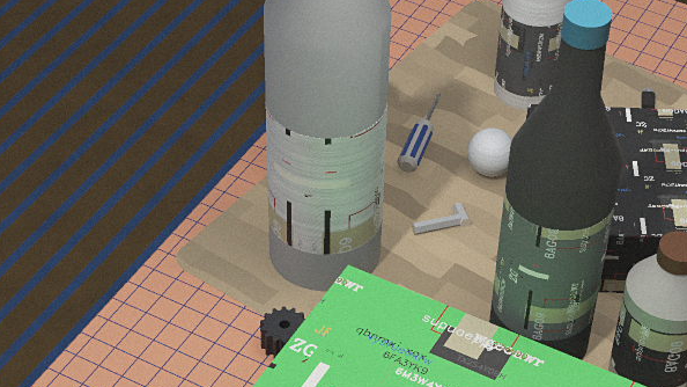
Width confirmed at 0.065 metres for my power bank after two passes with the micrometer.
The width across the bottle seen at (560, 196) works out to 0.074 metres.
